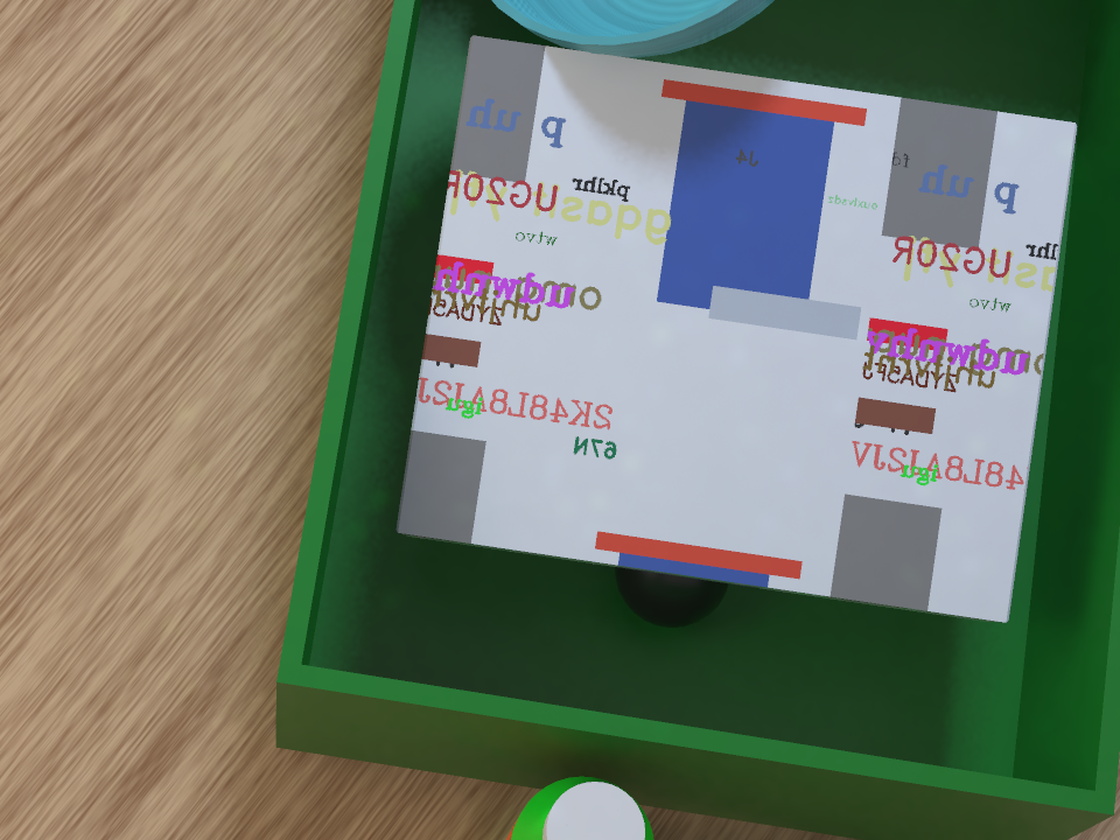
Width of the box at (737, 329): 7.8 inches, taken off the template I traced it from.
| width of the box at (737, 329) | 7.8 inches |
